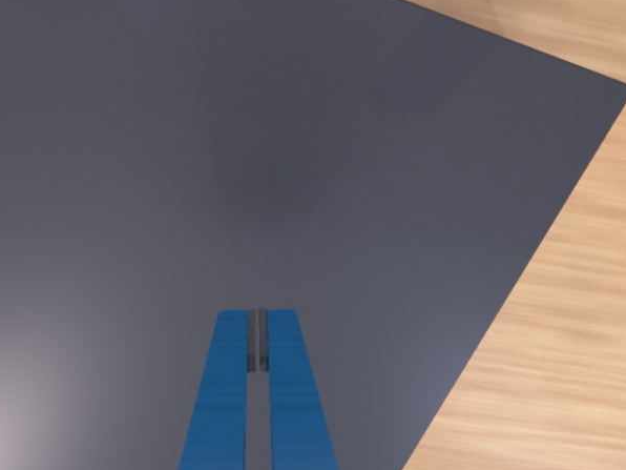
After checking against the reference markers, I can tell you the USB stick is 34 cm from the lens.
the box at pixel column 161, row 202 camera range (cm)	13
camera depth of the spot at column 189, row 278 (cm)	14
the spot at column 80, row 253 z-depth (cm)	13
